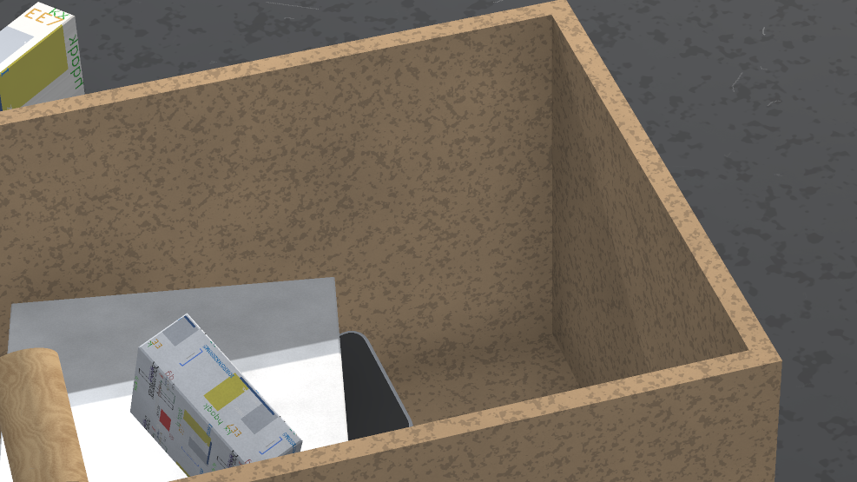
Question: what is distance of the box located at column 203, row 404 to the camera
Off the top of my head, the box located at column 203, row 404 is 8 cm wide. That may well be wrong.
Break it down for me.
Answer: Real span ~ 7.3 cm
Endpoints: (142, 345), (249, 462)
Span in pixels = sqrt((249 - 142)**2 + (462 - 345)**2) = 159 px
Focal length ~ 3080 px
Depth = focal length * real span / span in pixels = 3080 * 7.3 / 159 = 141.4 cm
